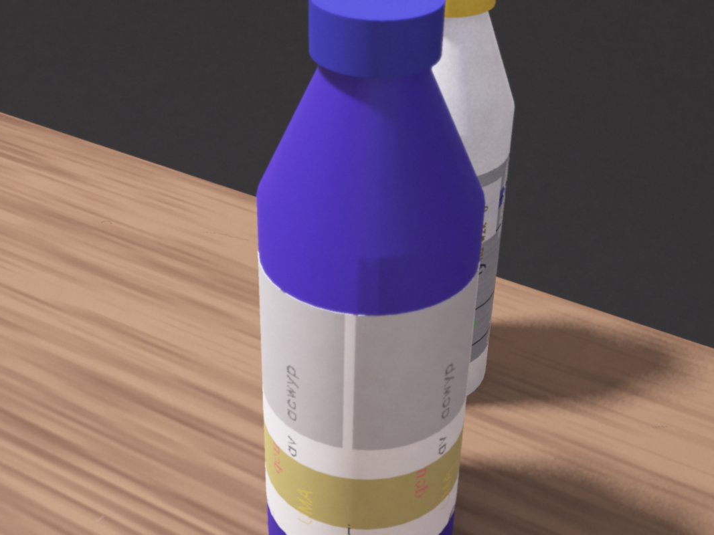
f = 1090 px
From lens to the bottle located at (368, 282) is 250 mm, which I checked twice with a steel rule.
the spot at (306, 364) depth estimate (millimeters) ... 269
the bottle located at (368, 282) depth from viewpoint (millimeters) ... 250
